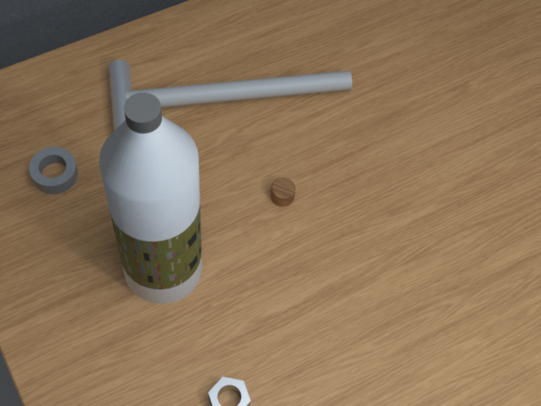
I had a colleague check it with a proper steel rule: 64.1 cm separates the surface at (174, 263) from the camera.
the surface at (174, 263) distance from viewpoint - 64.1 cm
